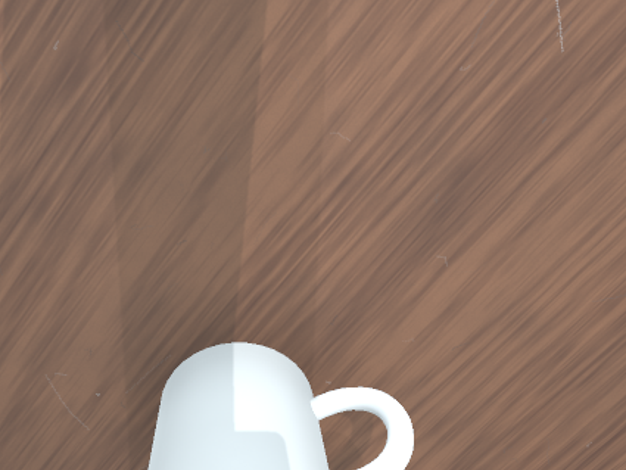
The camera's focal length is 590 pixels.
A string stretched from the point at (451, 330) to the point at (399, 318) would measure 26 mm.
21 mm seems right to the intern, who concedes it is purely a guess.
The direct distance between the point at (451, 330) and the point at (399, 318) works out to 26 mm.
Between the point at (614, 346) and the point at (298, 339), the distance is 153 mm.
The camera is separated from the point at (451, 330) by 278 mm.
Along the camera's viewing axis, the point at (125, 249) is 245 mm out.
